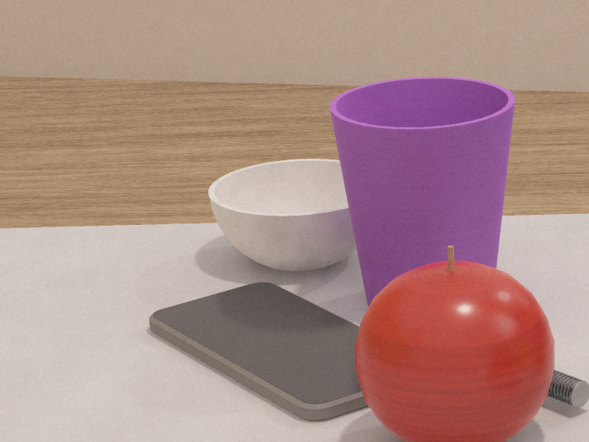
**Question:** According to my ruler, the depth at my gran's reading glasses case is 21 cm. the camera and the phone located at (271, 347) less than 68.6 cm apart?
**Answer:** no

